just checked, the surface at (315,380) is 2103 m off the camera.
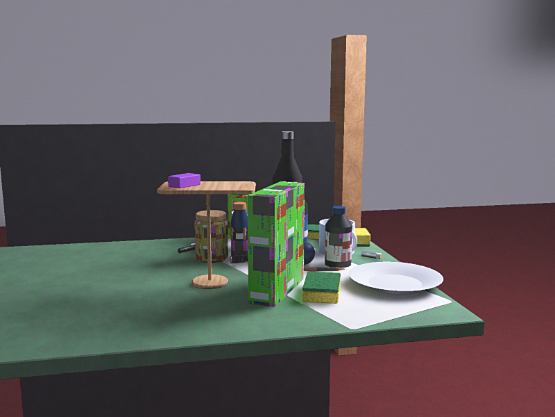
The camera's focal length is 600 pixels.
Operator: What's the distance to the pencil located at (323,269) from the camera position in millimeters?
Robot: 1360 millimeters.
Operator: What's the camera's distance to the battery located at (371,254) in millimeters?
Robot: 1464 millimeters.
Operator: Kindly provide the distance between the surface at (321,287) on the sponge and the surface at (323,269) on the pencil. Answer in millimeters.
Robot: 195 millimeters.
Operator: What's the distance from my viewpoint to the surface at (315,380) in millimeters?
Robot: That 2103 m doesn't fit this picture. I'd estimate 2103 millimeters.
